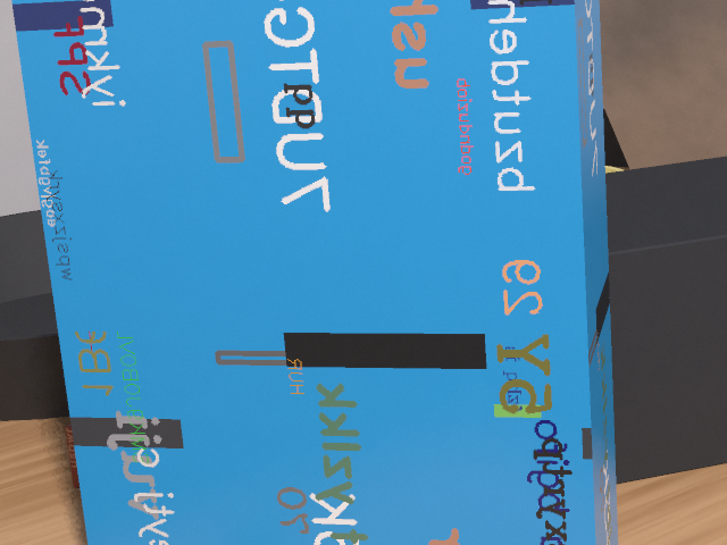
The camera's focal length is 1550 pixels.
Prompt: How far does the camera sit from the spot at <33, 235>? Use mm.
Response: 861 millimetres

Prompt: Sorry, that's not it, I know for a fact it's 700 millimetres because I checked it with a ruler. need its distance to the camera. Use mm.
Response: 700 millimetres

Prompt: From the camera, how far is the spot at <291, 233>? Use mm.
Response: 353 millimetres

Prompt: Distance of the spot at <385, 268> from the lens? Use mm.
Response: 350 millimetres

